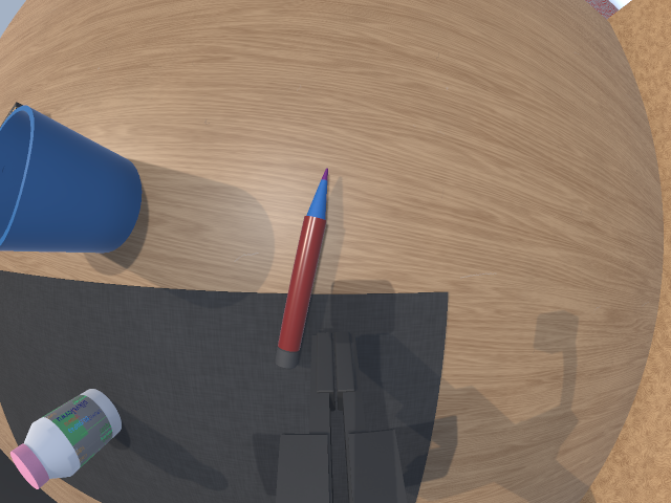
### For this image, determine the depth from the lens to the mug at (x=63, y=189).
0.085 m.

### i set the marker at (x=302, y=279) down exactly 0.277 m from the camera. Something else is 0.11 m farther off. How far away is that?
0.387 m.

